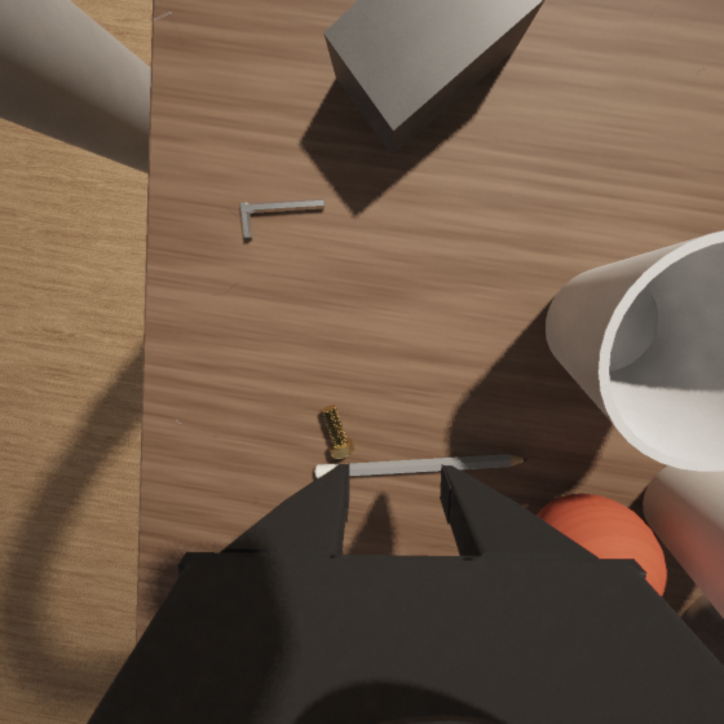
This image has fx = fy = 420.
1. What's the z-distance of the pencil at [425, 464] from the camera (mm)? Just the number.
214
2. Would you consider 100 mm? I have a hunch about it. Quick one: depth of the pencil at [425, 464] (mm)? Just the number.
214
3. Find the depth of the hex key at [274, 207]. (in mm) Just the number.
192
